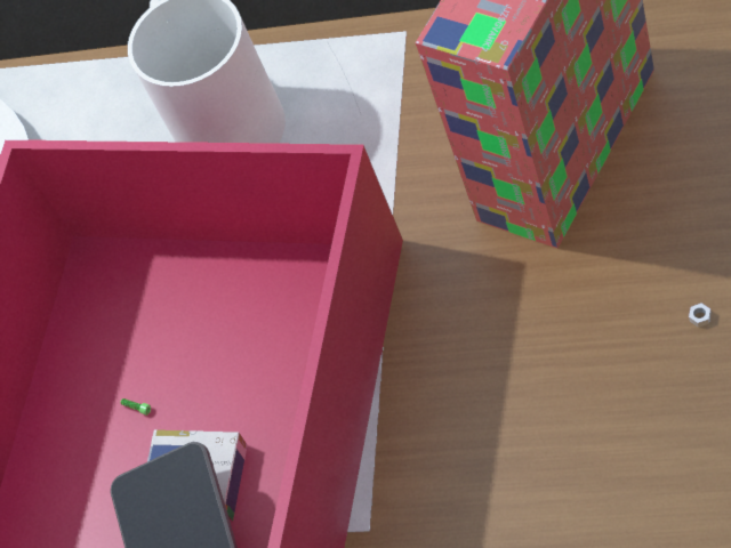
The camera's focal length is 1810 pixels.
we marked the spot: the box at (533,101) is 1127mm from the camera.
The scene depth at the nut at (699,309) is 1196mm.
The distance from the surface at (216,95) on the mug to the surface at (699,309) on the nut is 365mm.
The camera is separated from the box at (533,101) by 1127mm.
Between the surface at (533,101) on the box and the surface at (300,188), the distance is 188mm.
